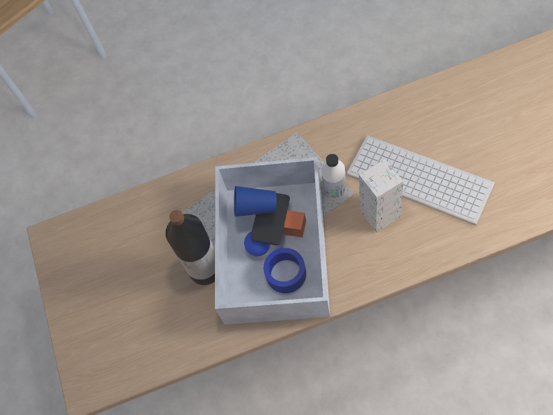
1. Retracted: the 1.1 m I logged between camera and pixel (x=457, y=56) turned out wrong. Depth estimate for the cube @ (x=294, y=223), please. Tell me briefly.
The cube @ (x=294, y=223) sits 1.81 m from the camera.
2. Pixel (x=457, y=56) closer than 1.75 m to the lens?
No
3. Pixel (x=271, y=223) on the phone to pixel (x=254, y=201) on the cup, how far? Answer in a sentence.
The direct distance between pixel (x=271, y=223) on the phone and pixel (x=254, y=201) on the cup works out to 0.08 m.
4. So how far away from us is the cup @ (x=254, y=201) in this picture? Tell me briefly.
The scene depth at the cup @ (x=254, y=201) is 1.76 m.
